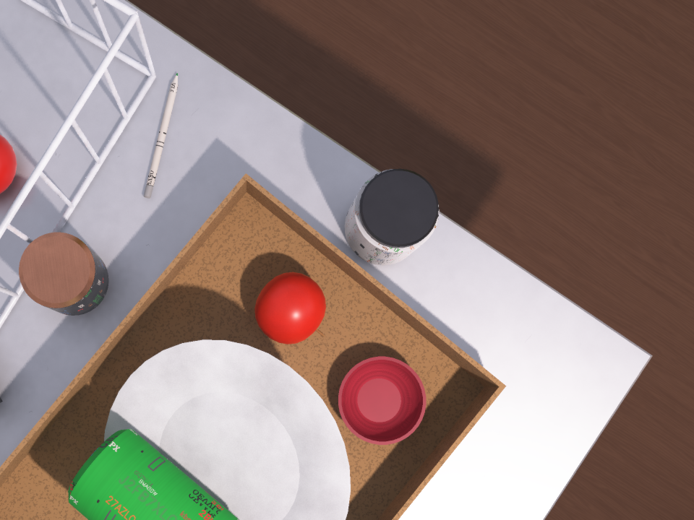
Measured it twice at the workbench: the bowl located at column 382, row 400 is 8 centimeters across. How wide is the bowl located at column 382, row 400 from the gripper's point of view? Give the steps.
Real span ~ 8.0 cm (given)
Answer: 8.0 cm
